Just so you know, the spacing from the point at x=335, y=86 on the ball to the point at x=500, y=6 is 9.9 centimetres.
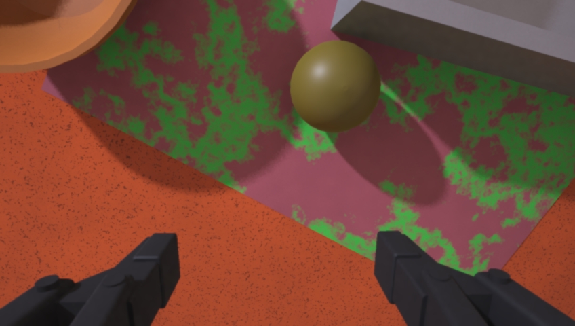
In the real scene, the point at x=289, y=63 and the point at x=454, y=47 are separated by 7.1 centimetres, point to point.
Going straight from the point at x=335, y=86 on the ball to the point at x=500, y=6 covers 9.9 centimetres.
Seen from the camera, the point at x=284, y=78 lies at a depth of 14.9 centimetres.
